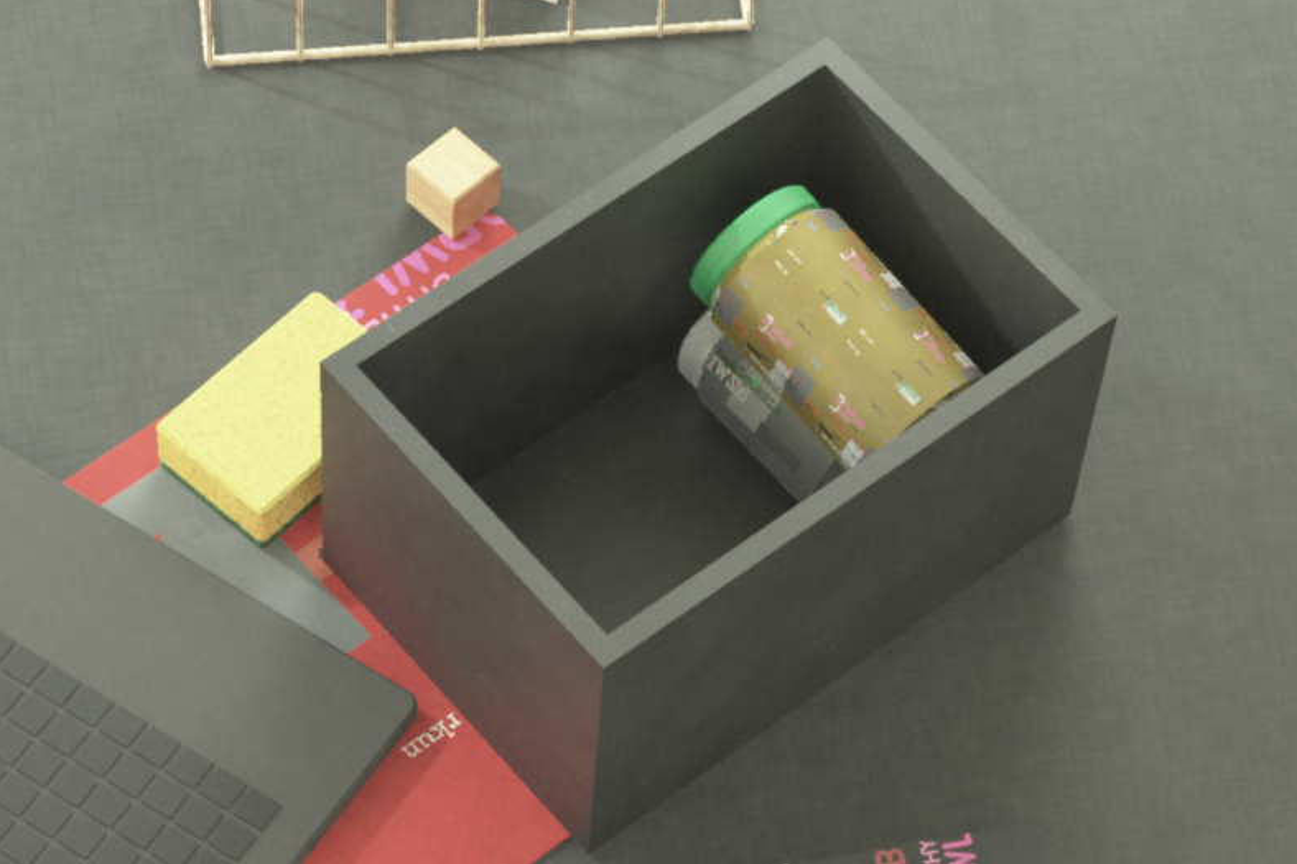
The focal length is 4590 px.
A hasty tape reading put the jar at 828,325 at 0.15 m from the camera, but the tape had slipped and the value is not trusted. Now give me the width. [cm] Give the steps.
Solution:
Depth: about 211.1 cm
Endpoints: (767, 380), (888, 272)
Size in the image = sqrt((888 - 767)^2 + (380 - 272)^2) = 162 px
Real size = depth * size in the image / focal length = 211.1 * 162 / 4590 = 7.5 cm
